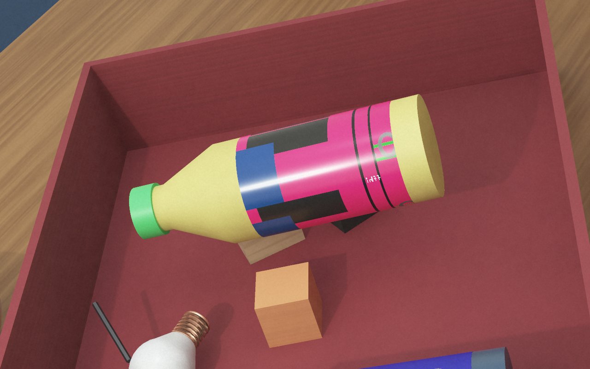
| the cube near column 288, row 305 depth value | 724 mm |
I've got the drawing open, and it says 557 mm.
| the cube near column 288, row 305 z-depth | 557 mm |
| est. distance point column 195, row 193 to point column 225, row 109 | 136 mm |
